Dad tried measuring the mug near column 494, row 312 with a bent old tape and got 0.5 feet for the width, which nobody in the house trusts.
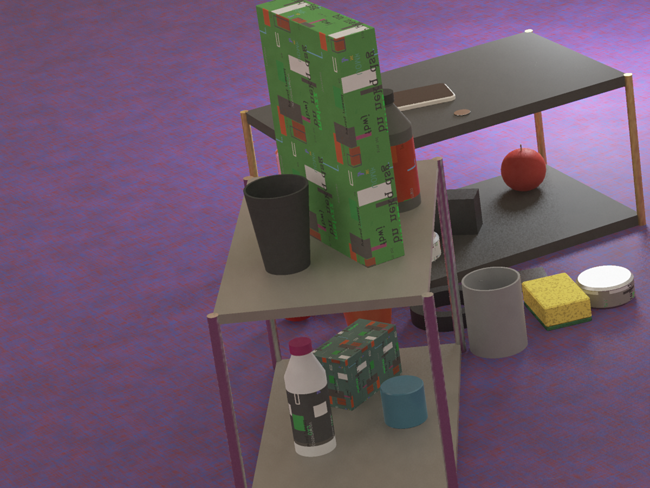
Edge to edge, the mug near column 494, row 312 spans 0.3 feet.
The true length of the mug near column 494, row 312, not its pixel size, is 0.4 feet.
